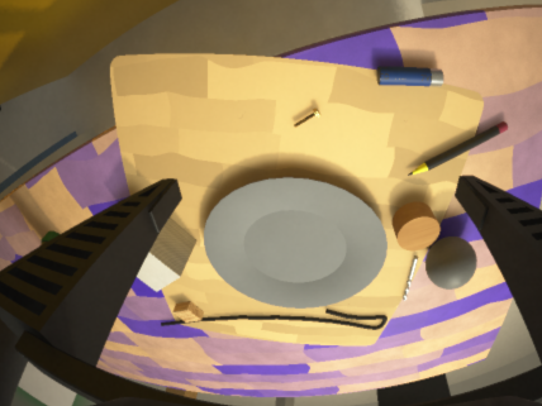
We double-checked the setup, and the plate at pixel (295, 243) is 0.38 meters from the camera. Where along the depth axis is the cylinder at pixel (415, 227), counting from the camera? 0.307 meters.
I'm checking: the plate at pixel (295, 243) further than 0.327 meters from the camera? Yes.
